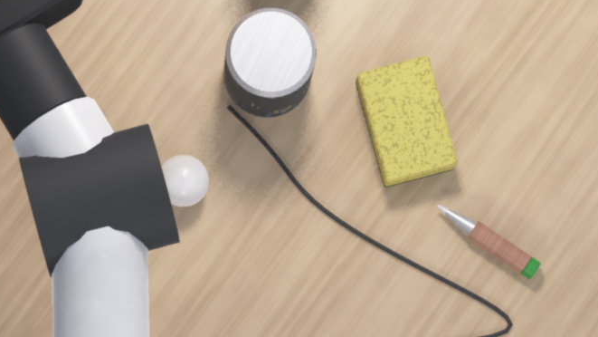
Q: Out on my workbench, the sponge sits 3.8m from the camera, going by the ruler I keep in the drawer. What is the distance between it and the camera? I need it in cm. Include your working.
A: Depth ≈ 380.0 cm (from the question)
Answer: 380.0 cm
